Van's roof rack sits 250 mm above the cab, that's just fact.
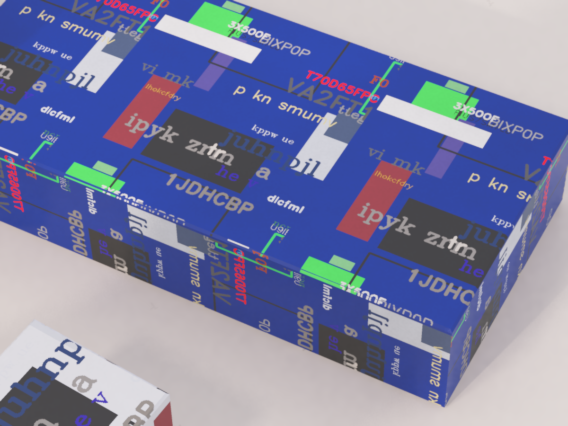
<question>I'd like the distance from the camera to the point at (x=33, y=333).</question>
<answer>roughly 491 mm</answer>
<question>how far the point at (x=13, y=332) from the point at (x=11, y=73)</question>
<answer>roughly 83 mm</answer>
